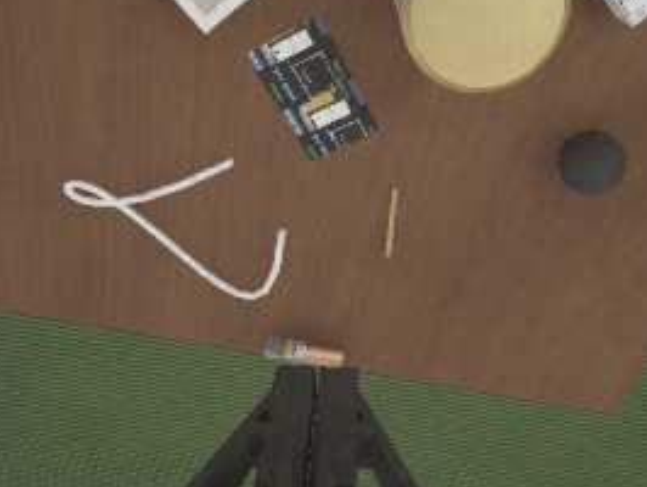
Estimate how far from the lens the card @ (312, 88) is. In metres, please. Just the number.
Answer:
0.368
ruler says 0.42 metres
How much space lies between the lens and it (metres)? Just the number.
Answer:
0.42
